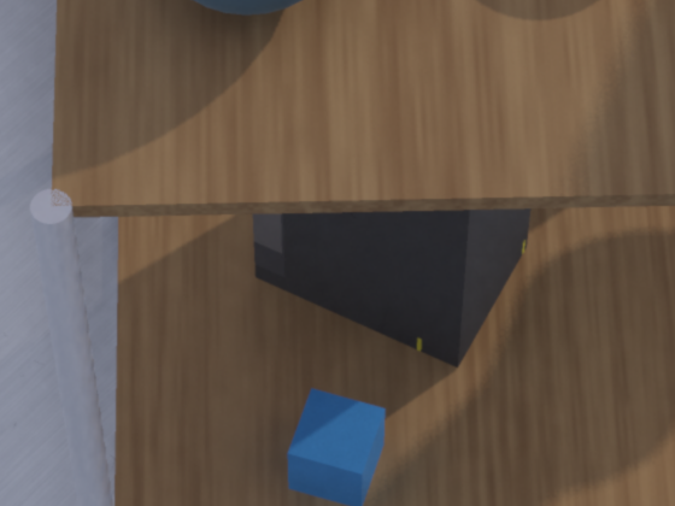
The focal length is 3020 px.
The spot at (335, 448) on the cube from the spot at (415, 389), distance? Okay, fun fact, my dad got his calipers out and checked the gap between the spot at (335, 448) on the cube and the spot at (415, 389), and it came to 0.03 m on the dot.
0.03 m
